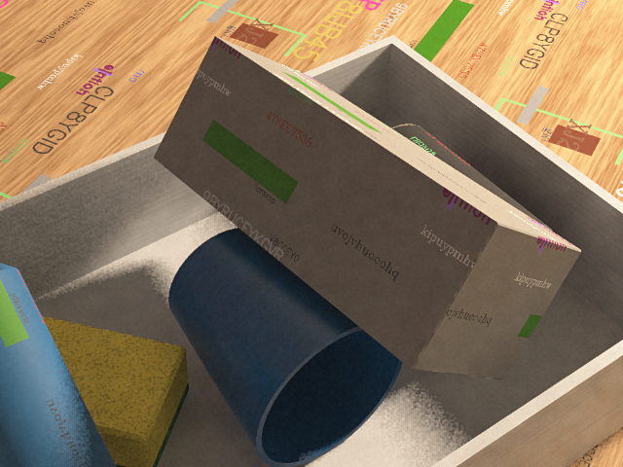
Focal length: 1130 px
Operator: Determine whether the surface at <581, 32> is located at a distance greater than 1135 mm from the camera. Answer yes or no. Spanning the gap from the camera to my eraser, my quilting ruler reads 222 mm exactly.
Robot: No.
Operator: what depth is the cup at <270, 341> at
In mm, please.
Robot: 511
